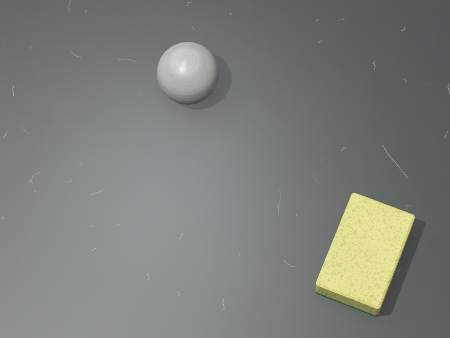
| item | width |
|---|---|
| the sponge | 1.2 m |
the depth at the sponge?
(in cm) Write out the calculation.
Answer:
1.2 m can't be right, so I'll go by the picture.
True size ≈ 6.9 cm
Endpoints: (332, 241), (397, 266)
Size in pixels = √((397 - 332)² + (266 - 241)²) = 70 px
Focal length ≈ 1280 px
Distance = focal length · true size / size in pixels = 1280 · 6.9 / 70 = 126.2 cm
